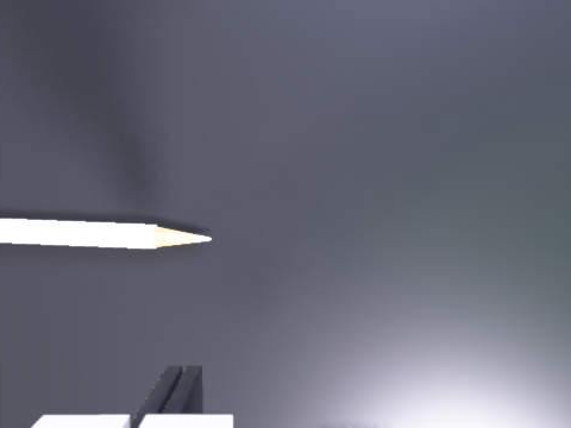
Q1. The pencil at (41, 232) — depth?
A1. 0.238 meters, roughly.

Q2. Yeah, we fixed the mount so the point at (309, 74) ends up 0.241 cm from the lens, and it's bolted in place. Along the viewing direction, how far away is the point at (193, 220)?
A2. Roughly 0.244 meters from the viewpoint.

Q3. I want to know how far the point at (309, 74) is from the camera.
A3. It looks closer to 0.241 meters, so I'd double-check that 0.241 cm.

